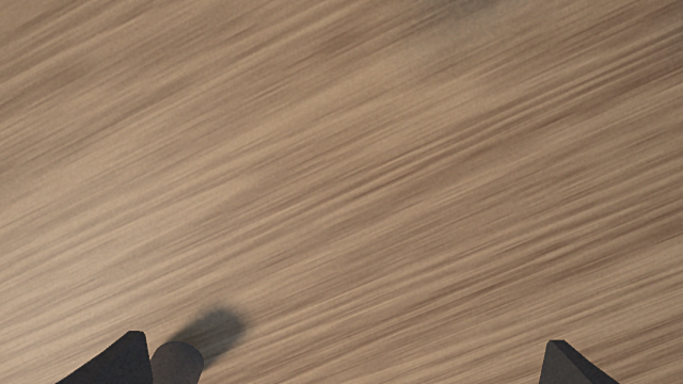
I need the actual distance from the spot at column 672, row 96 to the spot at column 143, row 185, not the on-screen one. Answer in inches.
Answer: 9 inches
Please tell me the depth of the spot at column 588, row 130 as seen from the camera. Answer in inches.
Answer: 7.5 inches
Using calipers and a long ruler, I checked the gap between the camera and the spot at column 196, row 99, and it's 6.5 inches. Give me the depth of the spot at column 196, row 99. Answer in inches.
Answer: 6.5 inches
